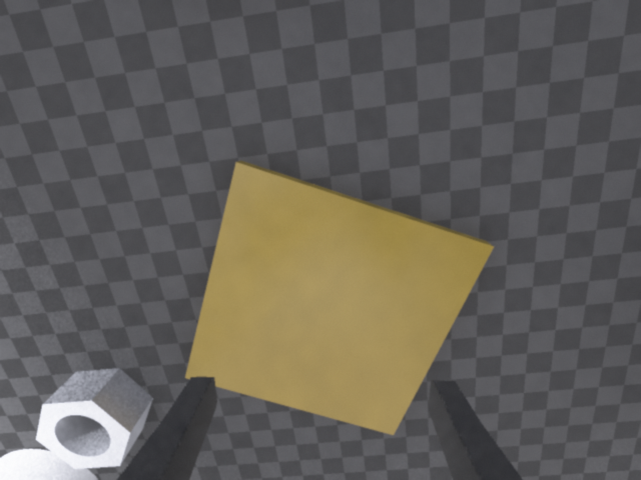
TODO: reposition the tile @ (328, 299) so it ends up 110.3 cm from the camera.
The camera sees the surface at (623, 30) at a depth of 11.1 cm.
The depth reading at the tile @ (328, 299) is 13.9 cm.
